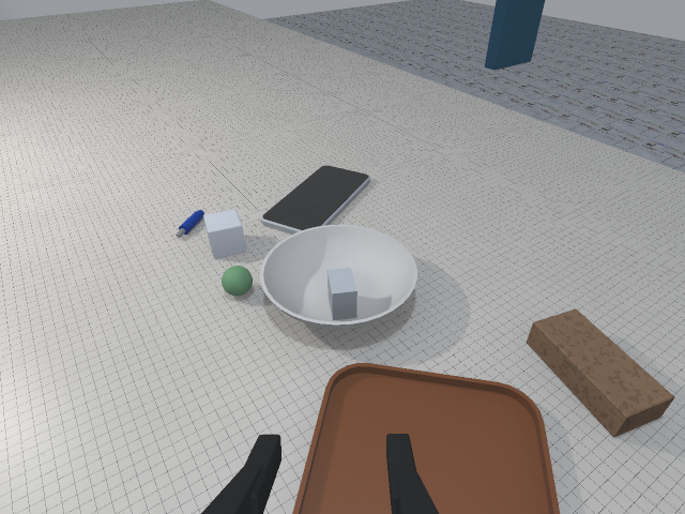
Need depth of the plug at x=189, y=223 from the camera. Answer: Close to 482 mm.
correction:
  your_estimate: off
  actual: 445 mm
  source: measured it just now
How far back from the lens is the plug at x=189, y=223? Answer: It's 445 mm, as stated.
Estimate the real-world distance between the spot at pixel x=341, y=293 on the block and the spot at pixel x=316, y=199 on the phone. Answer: It comes to 177 mm.
